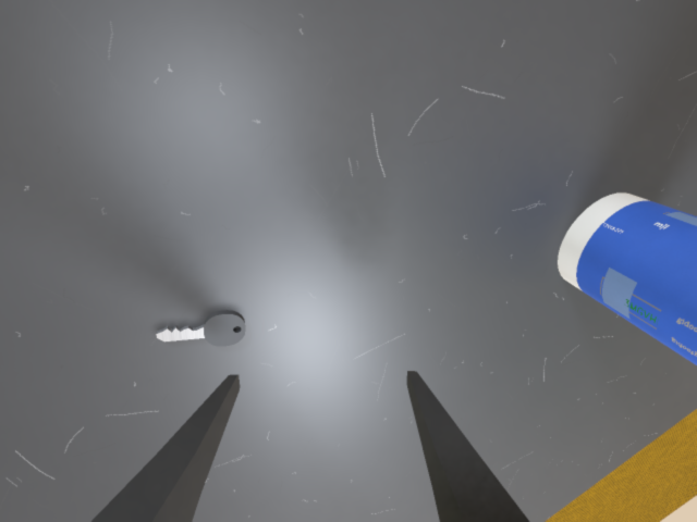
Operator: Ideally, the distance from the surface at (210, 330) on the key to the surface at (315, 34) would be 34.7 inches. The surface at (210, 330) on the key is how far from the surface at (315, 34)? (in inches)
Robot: 5.5 inches.
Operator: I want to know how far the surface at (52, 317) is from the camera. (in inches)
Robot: 6.4 inches.
